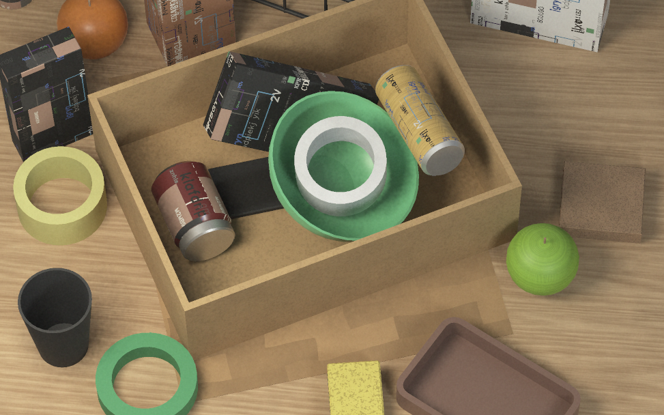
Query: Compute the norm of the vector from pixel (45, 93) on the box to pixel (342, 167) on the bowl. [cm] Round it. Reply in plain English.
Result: The distance from pixel (45, 93) on the box to pixel (342, 167) on the bowl is 35 centimeters.
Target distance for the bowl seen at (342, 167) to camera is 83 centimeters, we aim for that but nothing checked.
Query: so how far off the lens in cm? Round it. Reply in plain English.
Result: In camera coordinates, the bowl seen at (342, 167) has a depth of 321 centimeters.
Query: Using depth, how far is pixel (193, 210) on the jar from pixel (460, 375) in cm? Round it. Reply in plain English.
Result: As the crow flies, pixel (193, 210) on the jar to pixel (460, 375) is 35 centimeters.
